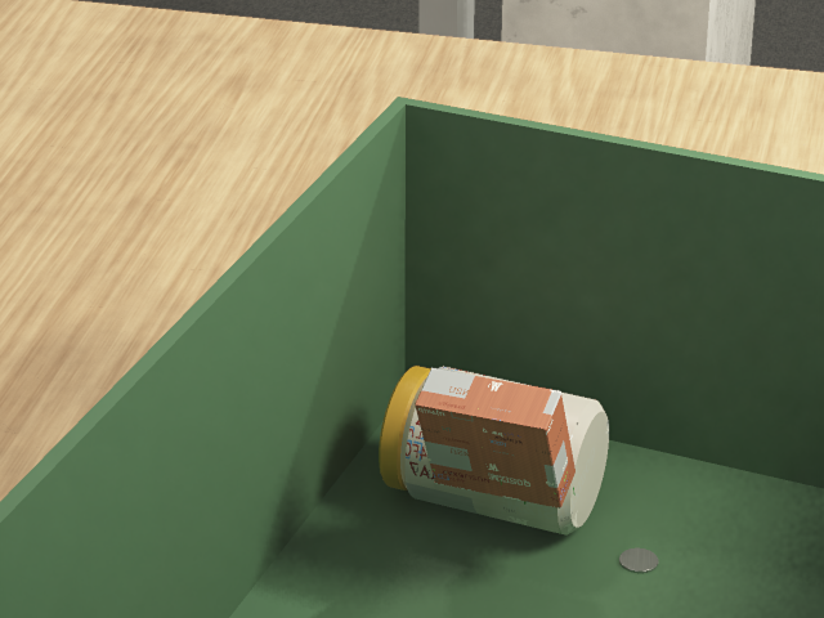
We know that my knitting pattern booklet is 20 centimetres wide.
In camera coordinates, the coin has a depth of 147 centimetres.
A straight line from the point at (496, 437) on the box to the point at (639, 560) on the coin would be 14 centimetres long.
